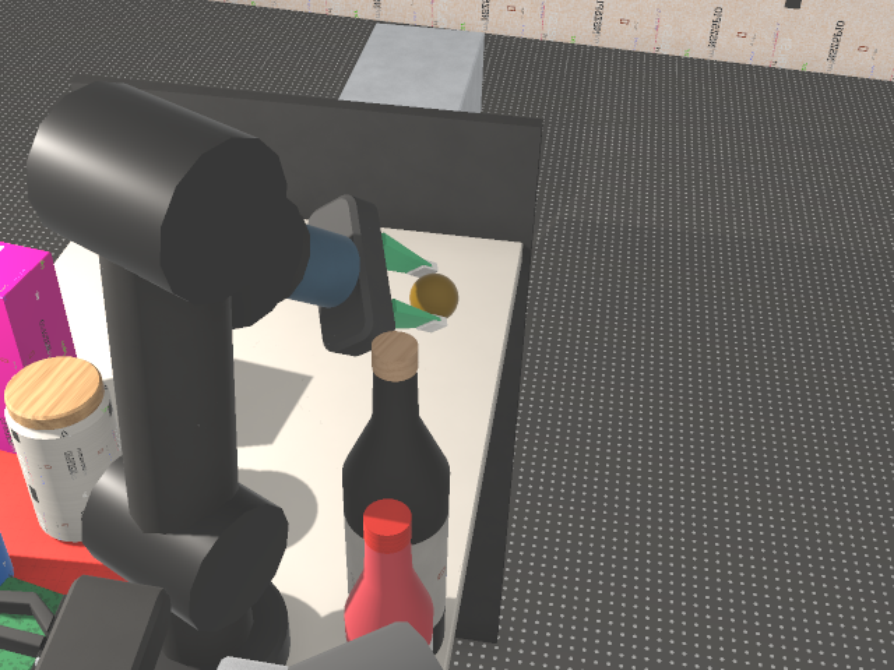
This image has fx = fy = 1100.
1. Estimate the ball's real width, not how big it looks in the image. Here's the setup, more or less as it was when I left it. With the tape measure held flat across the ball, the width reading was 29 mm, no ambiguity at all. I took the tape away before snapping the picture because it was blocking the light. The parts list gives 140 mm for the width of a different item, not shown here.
Based on your figure, 29 mm.
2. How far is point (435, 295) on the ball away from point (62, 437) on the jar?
Straight line: 237 mm.
